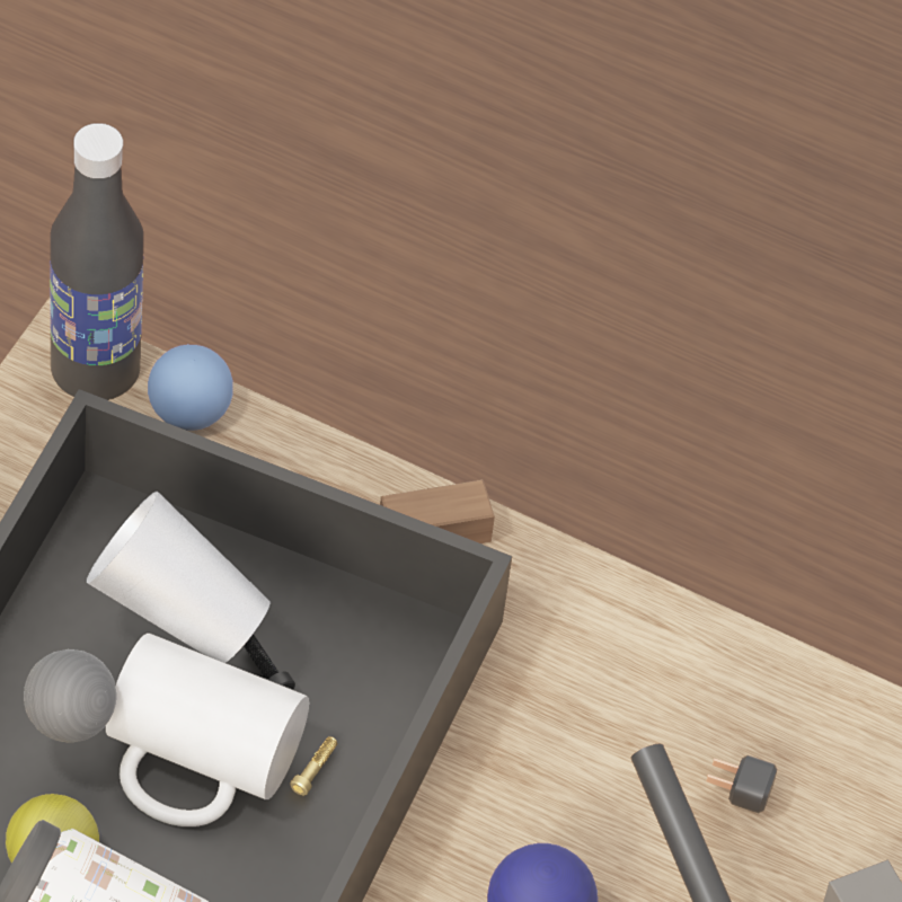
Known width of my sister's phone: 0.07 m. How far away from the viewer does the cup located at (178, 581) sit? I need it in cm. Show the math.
True span ≈ 6.0 cm
Edges: (152, 623), (213, 547)
Apparent span = √((213 - 152)² + (623 - 547)²) = 97 px
Focal length ≈ 4440 px
Depth = focal length × true span / apparent span = 4440 × 6.0 / 97 = 274.6 cm
